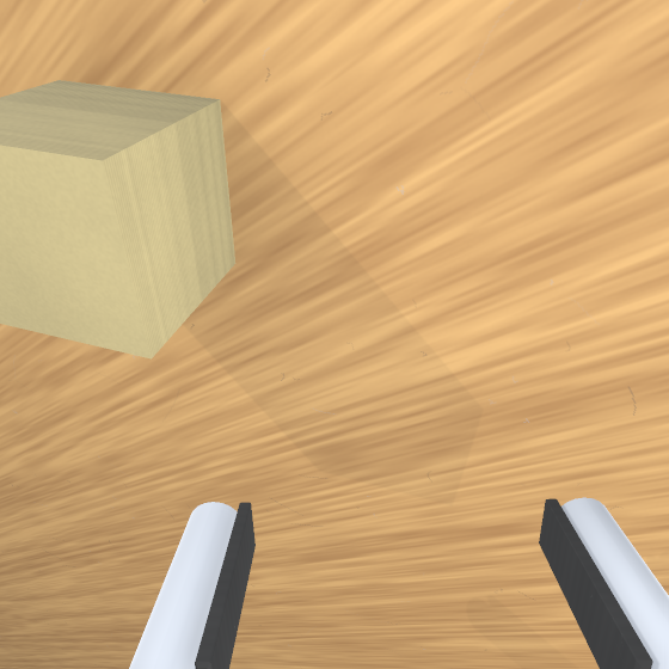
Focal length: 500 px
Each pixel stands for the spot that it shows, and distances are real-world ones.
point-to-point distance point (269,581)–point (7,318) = 15.9 centimeters
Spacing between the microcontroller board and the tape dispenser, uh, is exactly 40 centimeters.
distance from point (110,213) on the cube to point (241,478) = 11.6 centimeters
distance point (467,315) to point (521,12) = 5.4 centimeters
